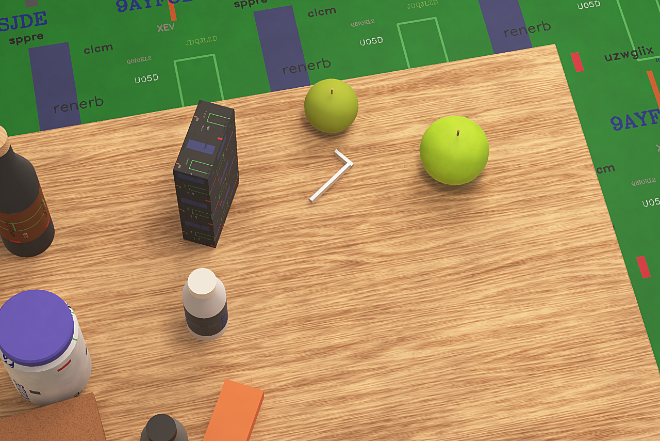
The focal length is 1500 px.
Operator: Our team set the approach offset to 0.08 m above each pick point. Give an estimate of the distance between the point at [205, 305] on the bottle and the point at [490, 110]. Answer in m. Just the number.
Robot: 0.45
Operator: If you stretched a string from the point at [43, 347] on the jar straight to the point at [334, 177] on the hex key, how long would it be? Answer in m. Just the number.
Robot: 0.42
